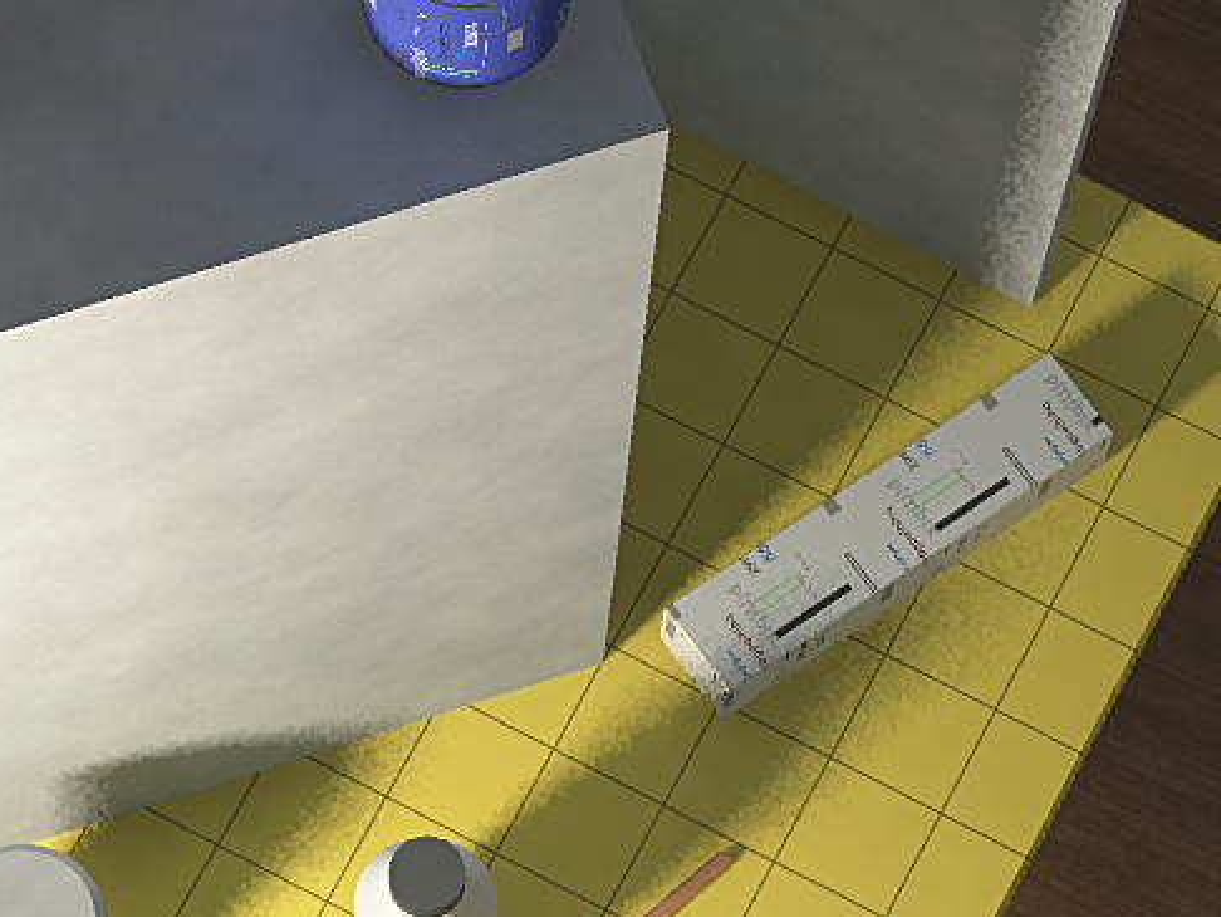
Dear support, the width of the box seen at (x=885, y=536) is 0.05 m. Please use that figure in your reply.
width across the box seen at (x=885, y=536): 0.05 m
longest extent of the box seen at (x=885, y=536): 0.2 m
